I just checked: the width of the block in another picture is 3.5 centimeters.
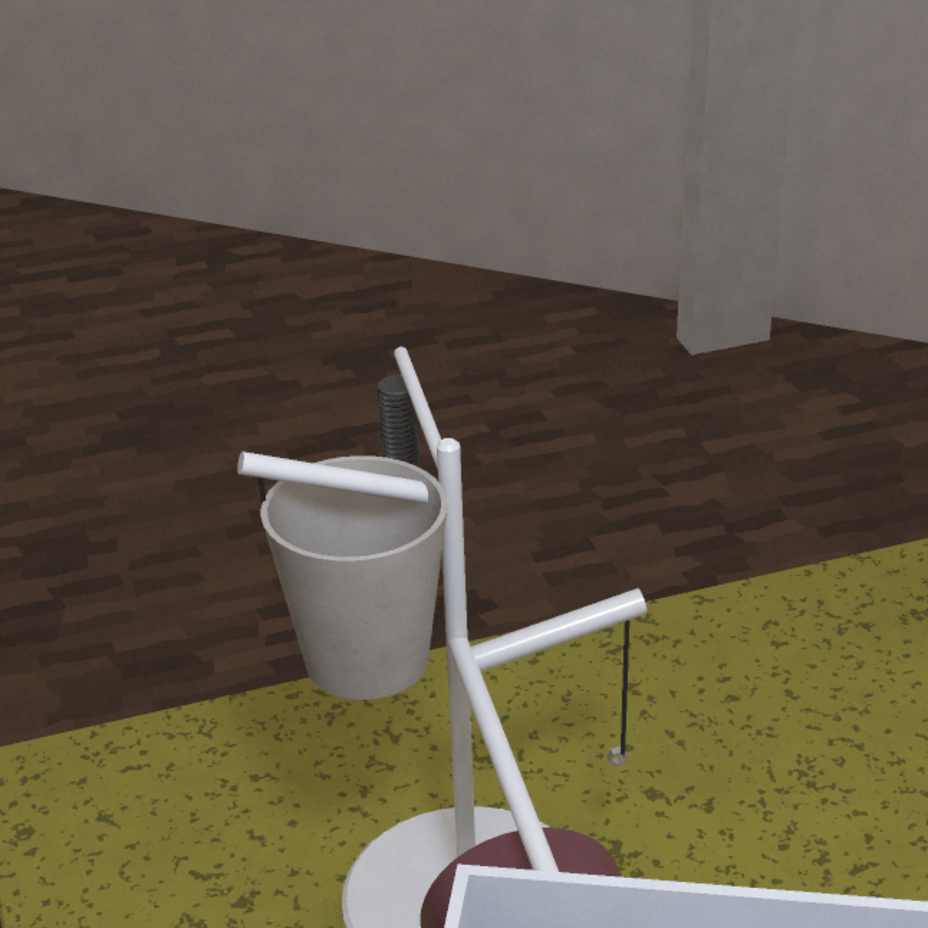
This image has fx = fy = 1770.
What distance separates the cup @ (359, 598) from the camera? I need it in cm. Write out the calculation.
Actual span ~ 7.4 cm
Edges: (276, 566), (437, 586)
Span in pixels = sqrt((437 - 276)**2 + (586 - 566)**2) = 162 px
Distance = focal length * actual span / span in pixels = 1770 * 7.4 / 162 = 80.9 cm
